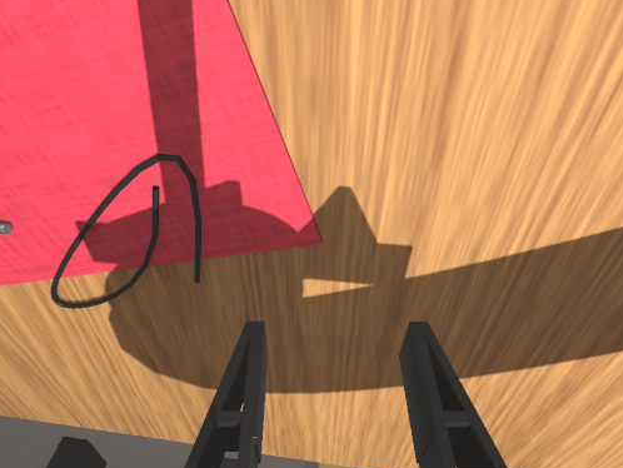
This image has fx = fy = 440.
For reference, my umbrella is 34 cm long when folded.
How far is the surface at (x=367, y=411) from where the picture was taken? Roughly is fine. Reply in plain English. The surface at (x=367, y=411) is at a depth of 33 cm.
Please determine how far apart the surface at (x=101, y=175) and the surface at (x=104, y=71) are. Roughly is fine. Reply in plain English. A straight line from the surface at (x=101, y=175) to the surface at (x=104, y=71) would be 5 cm long.
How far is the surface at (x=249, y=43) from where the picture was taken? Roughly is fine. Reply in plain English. The surface at (x=249, y=43) sits 16 cm from the camera.
